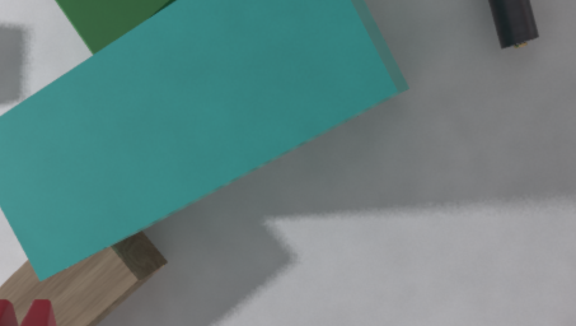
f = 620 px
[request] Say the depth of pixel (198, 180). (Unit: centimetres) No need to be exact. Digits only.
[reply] 19
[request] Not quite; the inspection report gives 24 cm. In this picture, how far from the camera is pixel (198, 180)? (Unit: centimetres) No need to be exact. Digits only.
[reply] 24
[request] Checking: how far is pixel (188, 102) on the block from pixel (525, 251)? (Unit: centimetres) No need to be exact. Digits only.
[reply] 19
